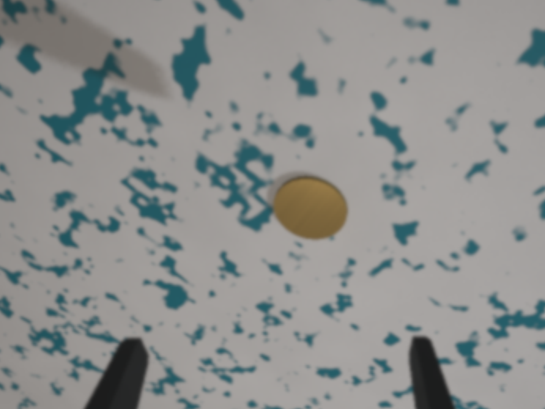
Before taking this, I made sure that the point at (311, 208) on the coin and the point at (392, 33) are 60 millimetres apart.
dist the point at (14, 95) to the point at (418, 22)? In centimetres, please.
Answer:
12.7
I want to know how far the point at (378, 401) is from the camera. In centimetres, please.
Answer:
20.6
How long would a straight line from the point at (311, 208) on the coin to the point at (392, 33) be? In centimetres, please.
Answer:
6
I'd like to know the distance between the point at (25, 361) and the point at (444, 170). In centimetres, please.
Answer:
23.9
